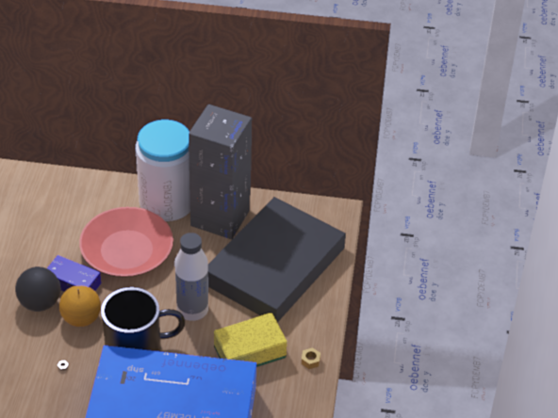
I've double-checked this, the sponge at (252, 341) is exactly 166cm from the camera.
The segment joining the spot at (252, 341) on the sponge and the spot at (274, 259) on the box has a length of 13cm.
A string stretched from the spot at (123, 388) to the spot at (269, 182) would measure 62cm.
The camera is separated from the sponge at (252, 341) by 166cm.
